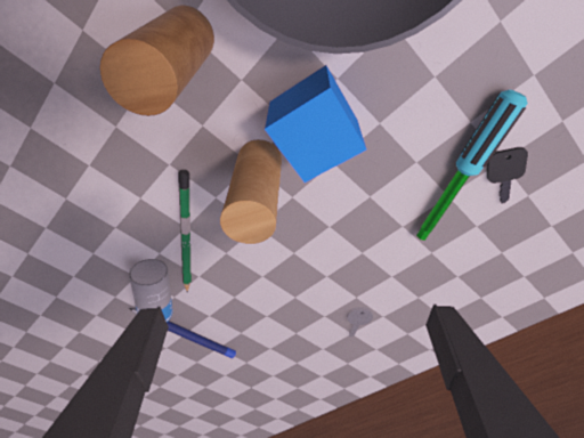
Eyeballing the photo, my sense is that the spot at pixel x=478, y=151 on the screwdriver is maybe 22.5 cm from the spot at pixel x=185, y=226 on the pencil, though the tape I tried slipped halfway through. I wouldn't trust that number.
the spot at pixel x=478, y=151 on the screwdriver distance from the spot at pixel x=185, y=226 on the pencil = 22.9 cm
